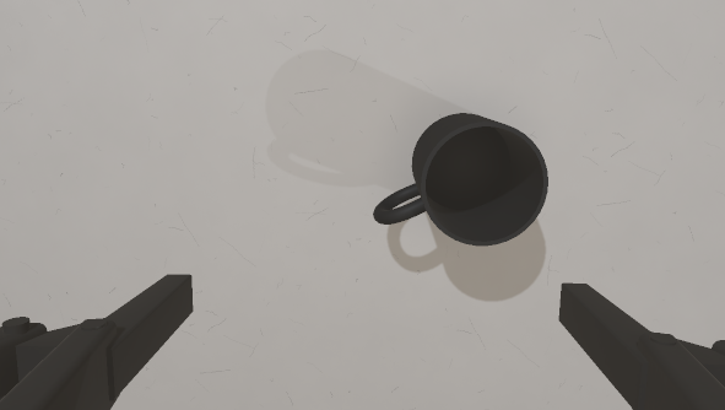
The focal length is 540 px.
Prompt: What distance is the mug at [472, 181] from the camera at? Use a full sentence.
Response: Seen from the camera, the mug at [472, 181] lies at a depth of 424 millimetres.

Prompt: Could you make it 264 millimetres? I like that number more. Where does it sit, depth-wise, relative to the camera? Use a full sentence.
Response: The mug at [472, 181] is at a depth of 424 millimetres.

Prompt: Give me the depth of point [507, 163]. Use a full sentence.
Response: Point [507, 163] is at a depth of 421 millimetres.

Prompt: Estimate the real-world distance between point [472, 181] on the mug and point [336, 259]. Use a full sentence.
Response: The straight-line distance between point [472, 181] on the mug and point [336, 259] is 128 millimetres.

